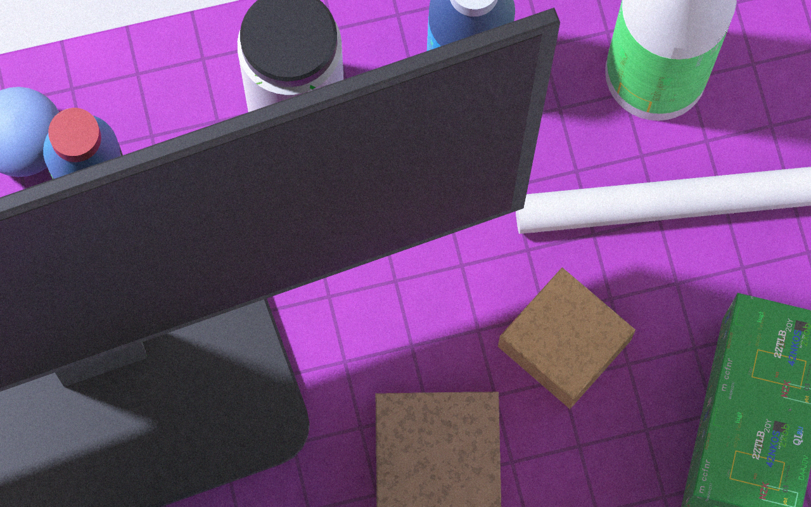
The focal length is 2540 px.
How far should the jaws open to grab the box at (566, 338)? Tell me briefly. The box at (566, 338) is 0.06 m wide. 0.06 m wide.
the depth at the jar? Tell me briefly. Depth: 1.46 m.
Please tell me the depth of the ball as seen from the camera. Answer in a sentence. The camera is 1.53 m from the ball.
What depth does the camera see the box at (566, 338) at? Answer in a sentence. It's 1.52 m away.
